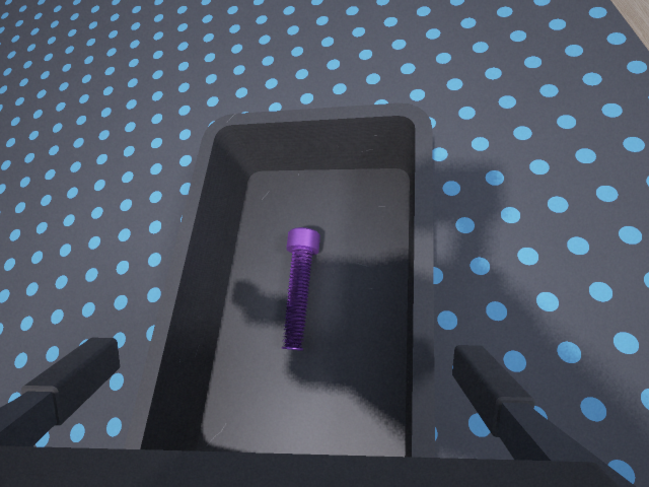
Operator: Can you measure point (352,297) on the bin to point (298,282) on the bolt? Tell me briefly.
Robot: Estimated: 31 mm.
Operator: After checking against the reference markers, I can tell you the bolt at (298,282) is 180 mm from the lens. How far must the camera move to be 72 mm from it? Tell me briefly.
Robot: That would be 108 mm.
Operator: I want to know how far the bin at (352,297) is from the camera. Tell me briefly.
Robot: It's 186 mm away.
